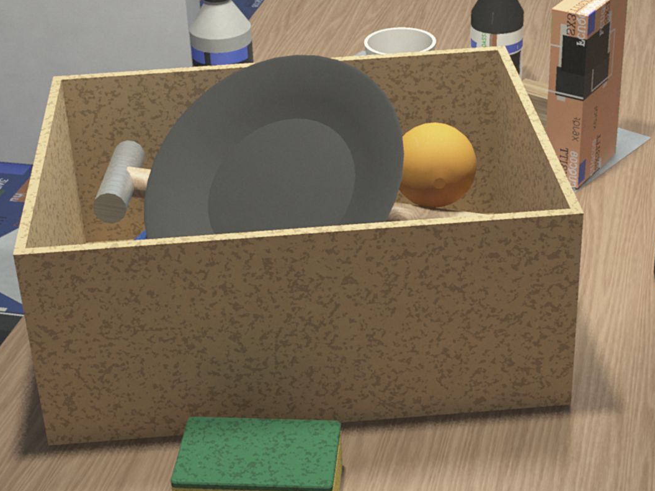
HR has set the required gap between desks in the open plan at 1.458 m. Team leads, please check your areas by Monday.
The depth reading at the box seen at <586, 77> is 1.289 m.
